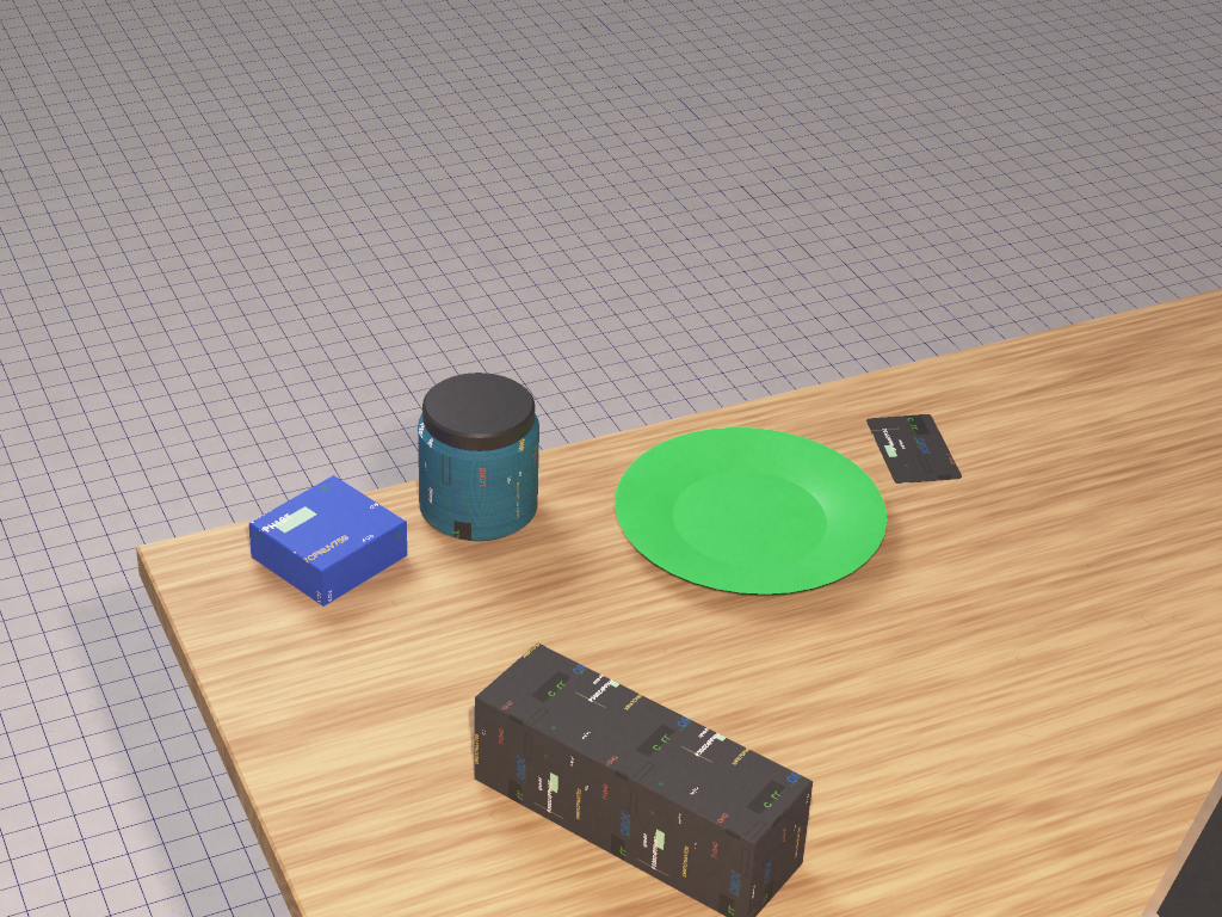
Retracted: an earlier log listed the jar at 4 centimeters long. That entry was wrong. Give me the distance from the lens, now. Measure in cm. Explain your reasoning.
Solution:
Real size: about 12.2 cm
Edge pixels: (478, 373), (478, 540)
Apparent size = 540 - 373 = 167 px
Focal length: about 2230 px
Depth = focal length * real size / apparent size = 2230 * 12.2 / 167 = 162.9 cm
